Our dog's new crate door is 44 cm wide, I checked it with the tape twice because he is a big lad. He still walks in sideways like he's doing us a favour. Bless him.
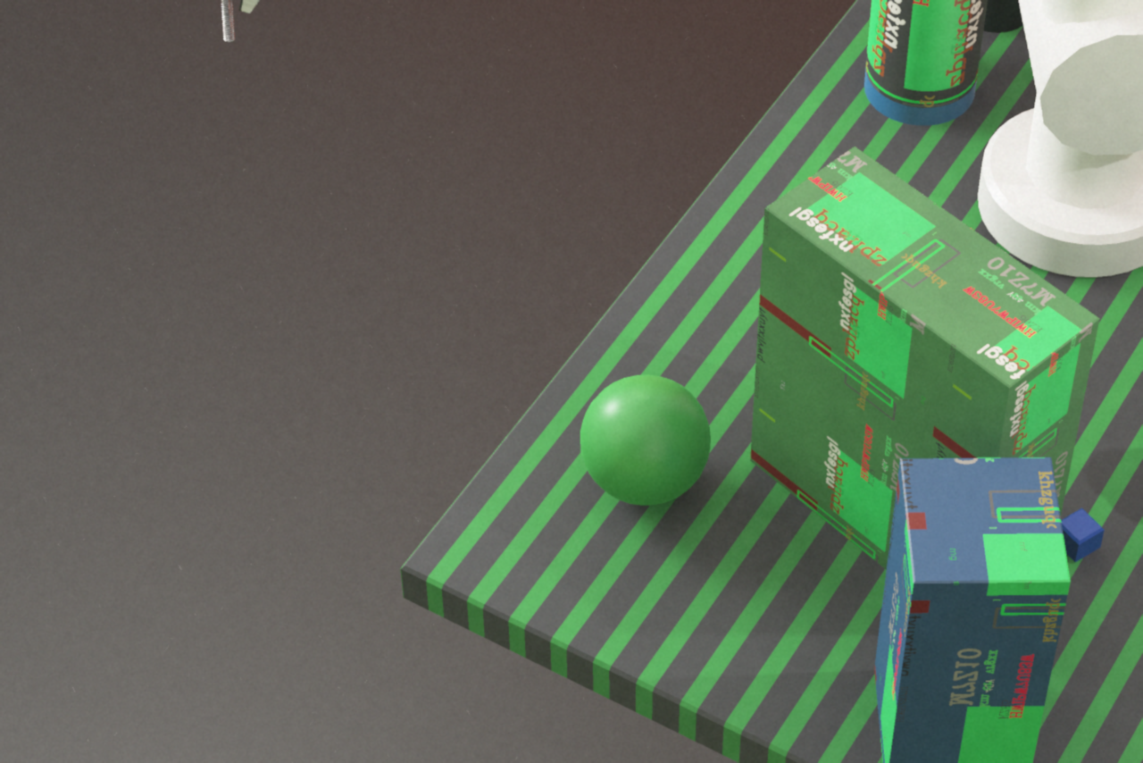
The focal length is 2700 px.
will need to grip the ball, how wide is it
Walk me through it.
Depth ≈ 143.3 cm
Edge pixels: (599, 394), (691, 485)
Apparent size = √((691 - 599)² + (485 - 394)²) = 129 px
Actual size = depth × apparent size / focal length = 143.3 × 129 / 2700 = 6.8 cm
